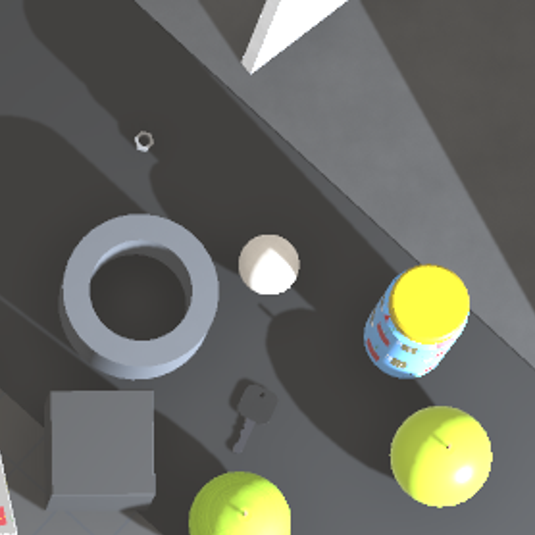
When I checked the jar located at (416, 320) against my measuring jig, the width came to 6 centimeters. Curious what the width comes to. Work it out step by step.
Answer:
Actual size ≈ 6.0 cm (as stated)
No estimate is needed, so the answer is 6.0 cm.
